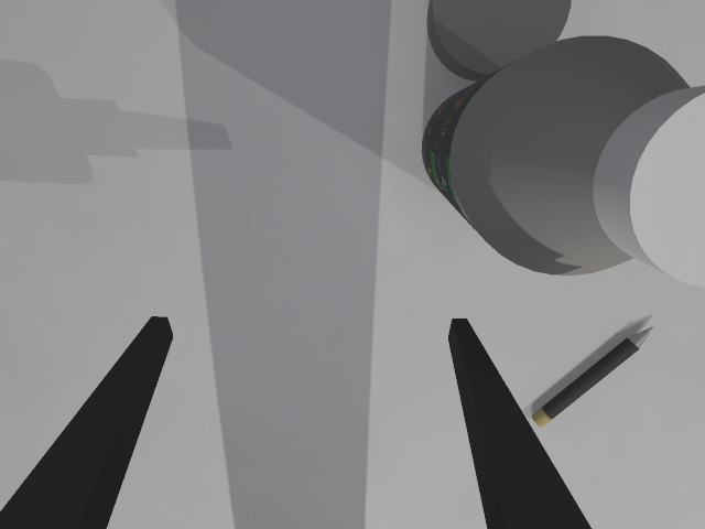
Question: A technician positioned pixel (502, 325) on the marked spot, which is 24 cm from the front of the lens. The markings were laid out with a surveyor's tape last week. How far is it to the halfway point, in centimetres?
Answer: 12 cm.

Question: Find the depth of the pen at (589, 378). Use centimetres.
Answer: ~23.7 cm.

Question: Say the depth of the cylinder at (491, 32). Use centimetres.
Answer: ~18.2 cm.

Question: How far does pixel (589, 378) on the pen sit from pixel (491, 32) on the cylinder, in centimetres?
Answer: ~16.7 cm.

